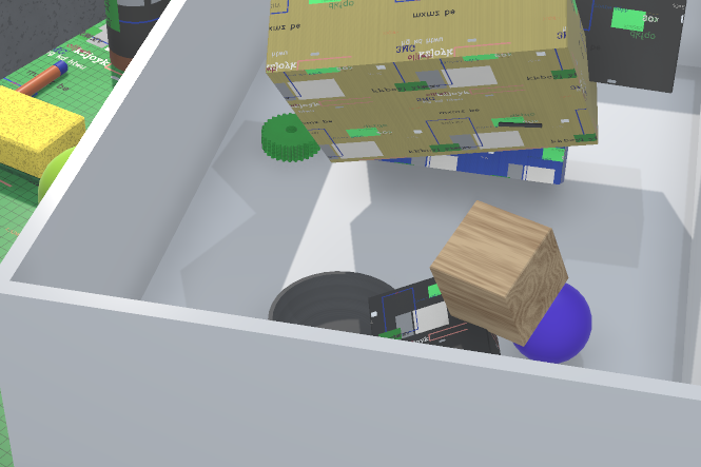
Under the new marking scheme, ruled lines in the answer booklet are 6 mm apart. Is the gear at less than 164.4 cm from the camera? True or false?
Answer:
True.
